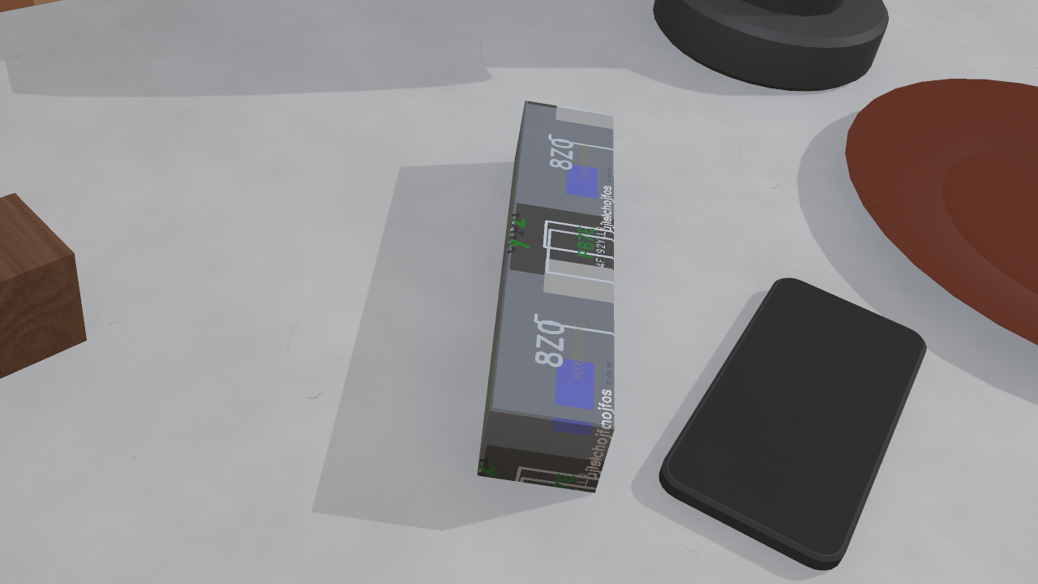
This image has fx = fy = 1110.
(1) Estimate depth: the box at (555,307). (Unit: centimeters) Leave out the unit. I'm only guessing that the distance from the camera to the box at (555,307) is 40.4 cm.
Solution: 42
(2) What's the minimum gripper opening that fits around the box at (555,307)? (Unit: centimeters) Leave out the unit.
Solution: 4.4
